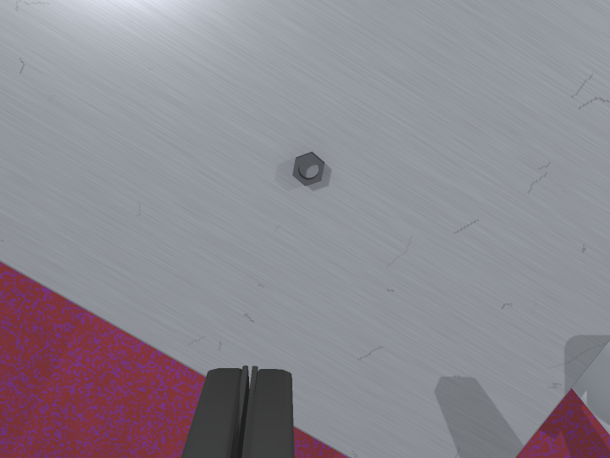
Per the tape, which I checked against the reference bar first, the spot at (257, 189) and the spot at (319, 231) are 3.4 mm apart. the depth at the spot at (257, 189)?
25.1 centimeters
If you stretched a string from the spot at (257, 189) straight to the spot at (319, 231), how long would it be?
It looks closer to 3.4 centimeters, so I'd double-check that 3.4 mm.
